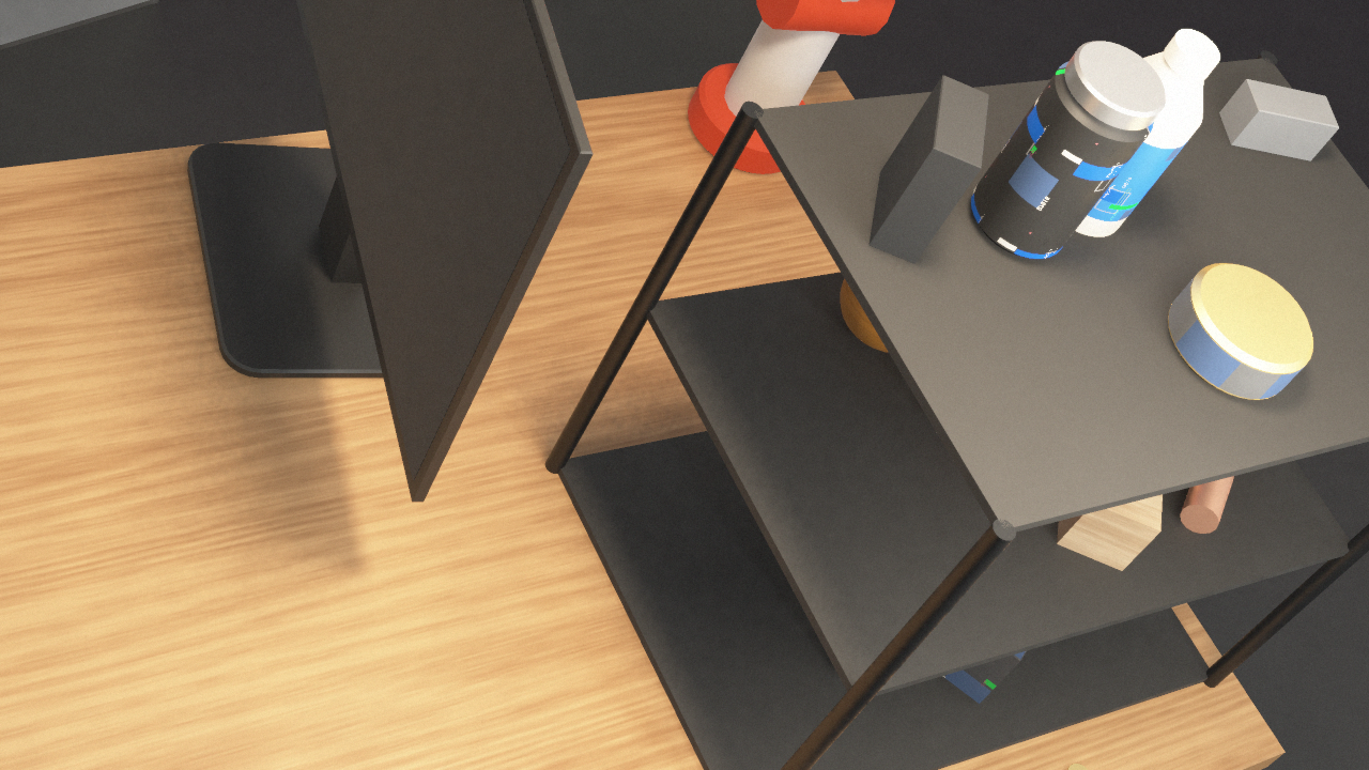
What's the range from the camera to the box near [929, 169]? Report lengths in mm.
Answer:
1168
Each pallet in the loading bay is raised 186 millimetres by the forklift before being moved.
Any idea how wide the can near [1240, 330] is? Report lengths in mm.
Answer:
82
